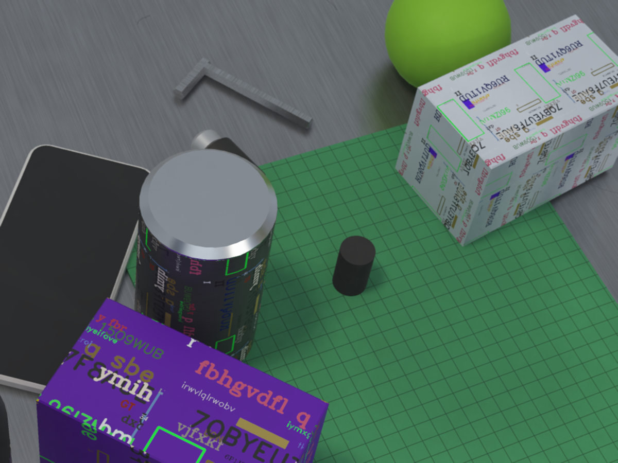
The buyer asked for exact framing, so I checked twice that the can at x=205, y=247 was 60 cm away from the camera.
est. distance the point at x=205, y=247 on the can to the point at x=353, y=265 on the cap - 12 cm
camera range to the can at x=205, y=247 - 60 cm
